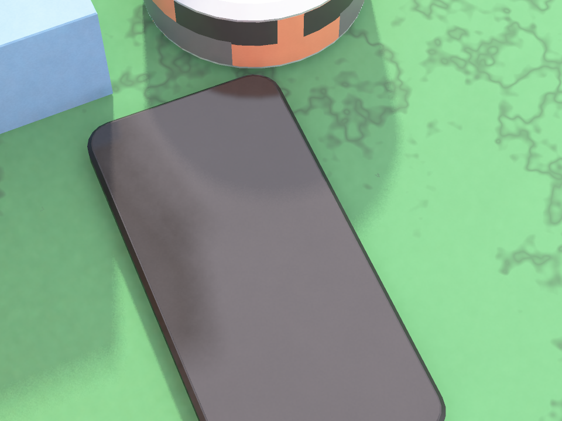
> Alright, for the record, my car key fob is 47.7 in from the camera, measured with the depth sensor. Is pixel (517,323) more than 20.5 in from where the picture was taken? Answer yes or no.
no
